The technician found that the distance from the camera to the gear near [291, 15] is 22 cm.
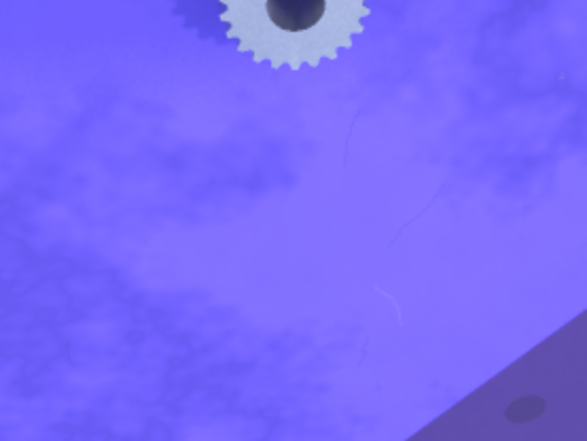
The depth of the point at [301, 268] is 29 cm.
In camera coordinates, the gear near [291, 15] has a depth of 22 cm.
